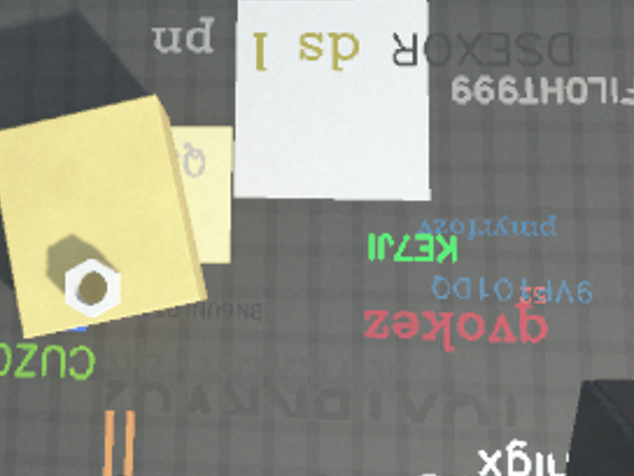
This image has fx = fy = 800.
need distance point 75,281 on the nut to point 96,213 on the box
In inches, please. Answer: roughly 1 inch
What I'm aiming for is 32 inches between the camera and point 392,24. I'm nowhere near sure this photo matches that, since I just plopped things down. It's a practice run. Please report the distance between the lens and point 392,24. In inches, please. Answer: roughly 14 inches
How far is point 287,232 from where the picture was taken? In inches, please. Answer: roughly 14 inches
